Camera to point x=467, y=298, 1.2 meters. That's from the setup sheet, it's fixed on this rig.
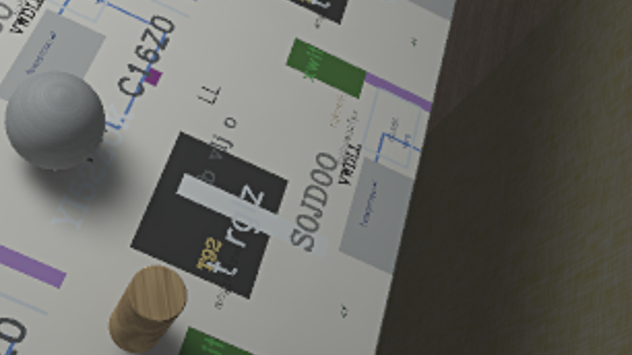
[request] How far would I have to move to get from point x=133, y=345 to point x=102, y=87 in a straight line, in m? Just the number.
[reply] 0.19
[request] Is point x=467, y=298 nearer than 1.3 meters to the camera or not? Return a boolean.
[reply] true
